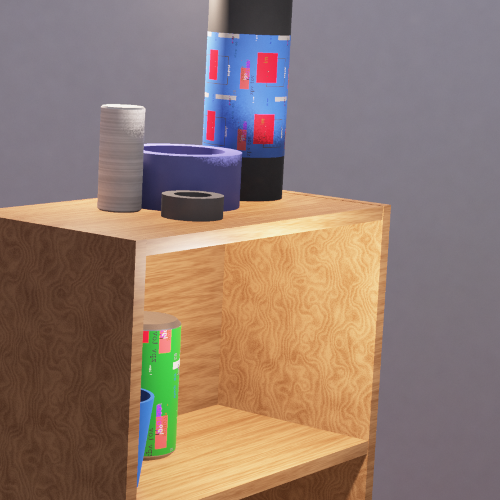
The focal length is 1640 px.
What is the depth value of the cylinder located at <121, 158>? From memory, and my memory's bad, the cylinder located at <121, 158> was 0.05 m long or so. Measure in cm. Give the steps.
Actual size ≈ 9.0 cm
Endpoints: (119, 212), (123, 104)
Size in the image = √((123 - 119)² + (212 - 104)²) = 108 px
Depth = focal length · actual size / size in the image = 1640 · 9.0 / 108 = 136.7 cm
